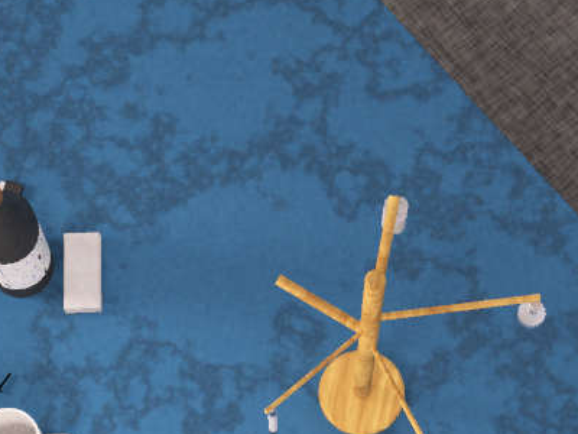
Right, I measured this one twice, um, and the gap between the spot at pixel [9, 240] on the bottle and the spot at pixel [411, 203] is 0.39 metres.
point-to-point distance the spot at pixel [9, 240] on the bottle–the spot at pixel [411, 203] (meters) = 0.39
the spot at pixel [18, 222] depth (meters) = 1.81
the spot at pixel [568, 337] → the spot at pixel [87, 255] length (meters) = 0.44
